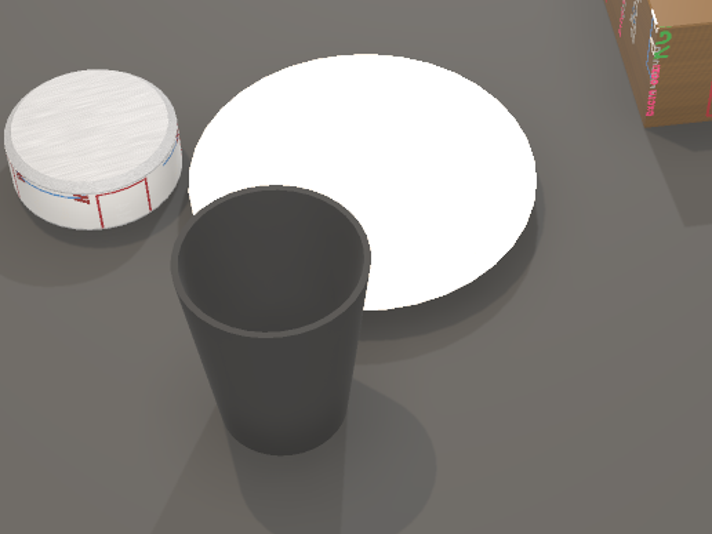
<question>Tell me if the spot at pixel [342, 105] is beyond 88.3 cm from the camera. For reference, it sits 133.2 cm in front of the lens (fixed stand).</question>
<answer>yes</answer>
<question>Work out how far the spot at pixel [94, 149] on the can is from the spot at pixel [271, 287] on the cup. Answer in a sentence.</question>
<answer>It comes to 17.9 cm.</answer>
